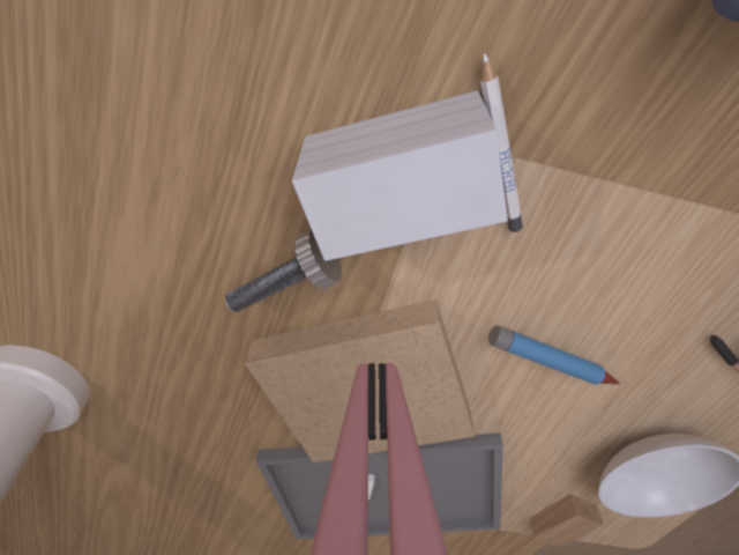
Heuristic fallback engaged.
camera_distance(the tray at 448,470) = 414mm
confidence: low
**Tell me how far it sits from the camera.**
Roughly 497mm.

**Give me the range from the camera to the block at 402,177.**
Roughly 242mm.

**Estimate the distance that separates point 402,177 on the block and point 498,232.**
Roughly 110mm.

